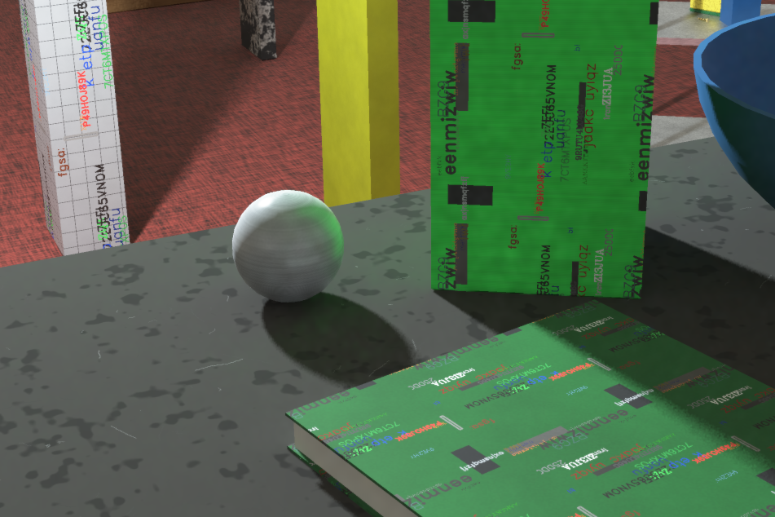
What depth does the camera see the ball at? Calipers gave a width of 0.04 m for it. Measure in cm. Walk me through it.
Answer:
Physical size ≈ 4.0 cm (given)
Edge pixels: (232, 246), (343, 246)
Size in pixels = 343 - 232 = 111 px
Focal length ≈ 1450 px
Depth = focal length * physical size / size in pixels = 1450 * 4.0 / 111 = 52.3 cm
